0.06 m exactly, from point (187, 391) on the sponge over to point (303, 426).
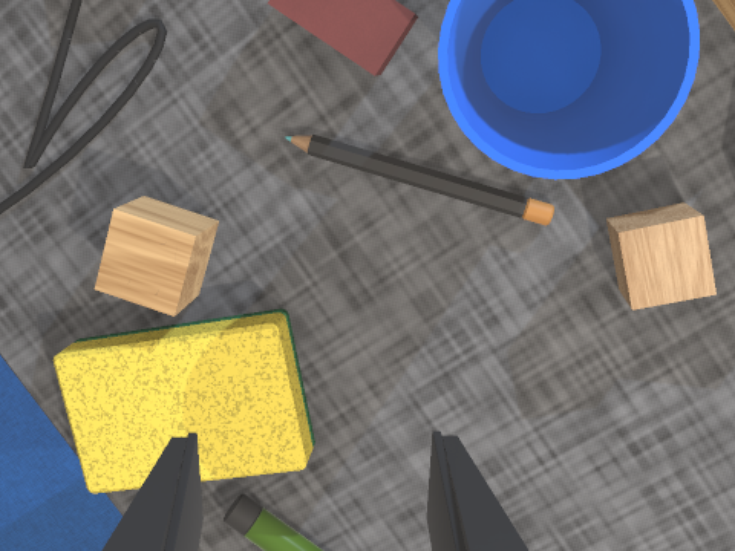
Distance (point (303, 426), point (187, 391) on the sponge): 0.06 m.
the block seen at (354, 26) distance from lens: 0.39 m.
